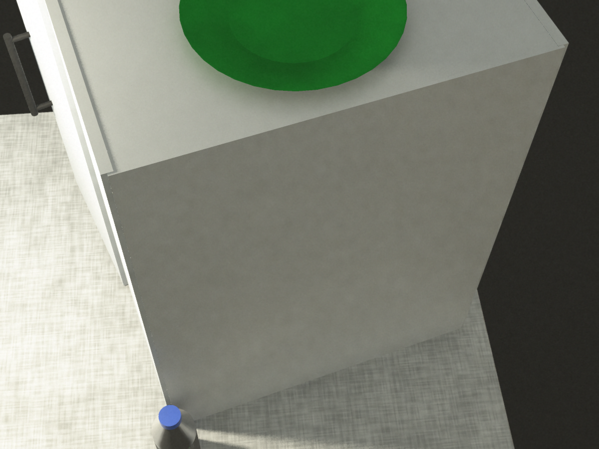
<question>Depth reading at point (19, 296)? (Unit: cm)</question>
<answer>146.7 cm</answer>
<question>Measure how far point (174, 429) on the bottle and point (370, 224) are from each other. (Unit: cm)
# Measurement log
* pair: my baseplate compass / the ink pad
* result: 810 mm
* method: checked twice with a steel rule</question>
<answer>39.7 cm</answer>
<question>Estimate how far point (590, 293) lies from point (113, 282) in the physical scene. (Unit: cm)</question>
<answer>149.5 cm</answer>
